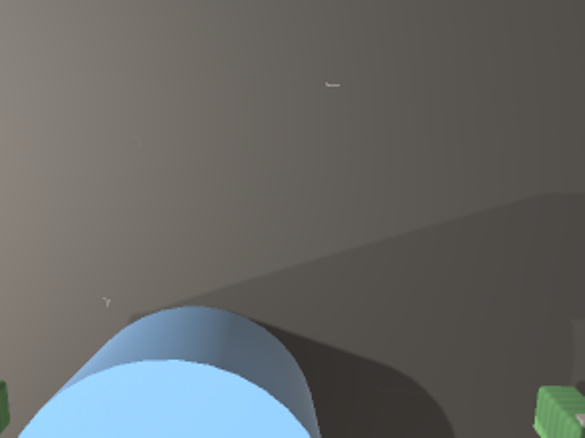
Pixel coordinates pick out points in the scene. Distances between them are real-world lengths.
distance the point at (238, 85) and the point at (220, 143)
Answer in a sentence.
The Euclidean distance from the point at (238, 85) to the point at (220, 143) measures 13 mm.

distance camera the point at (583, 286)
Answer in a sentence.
The camera is separated from the point at (583, 286) by 151 mm.

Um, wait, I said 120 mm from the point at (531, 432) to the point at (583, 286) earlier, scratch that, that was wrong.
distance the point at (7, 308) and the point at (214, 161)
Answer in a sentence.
A straight line from the point at (7, 308) to the point at (214, 161) would be 58 mm long.

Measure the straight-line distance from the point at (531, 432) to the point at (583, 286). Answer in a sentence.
The Euclidean distance from the point at (531, 432) to the point at (583, 286) measures 37 mm.

